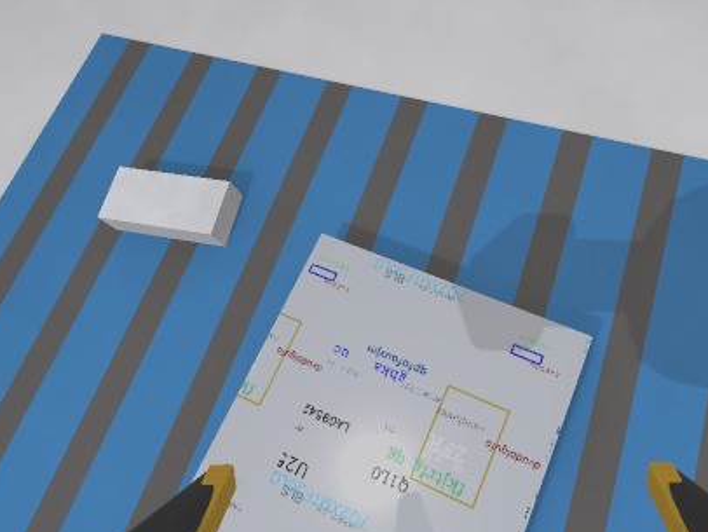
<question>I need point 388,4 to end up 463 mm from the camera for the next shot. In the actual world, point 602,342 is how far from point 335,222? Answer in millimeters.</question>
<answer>about 134 mm</answer>
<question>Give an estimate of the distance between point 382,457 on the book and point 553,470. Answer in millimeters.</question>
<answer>about 68 mm</answer>
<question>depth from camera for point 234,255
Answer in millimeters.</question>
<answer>about 319 mm</answer>
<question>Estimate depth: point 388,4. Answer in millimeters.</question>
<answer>about 352 mm</answer>
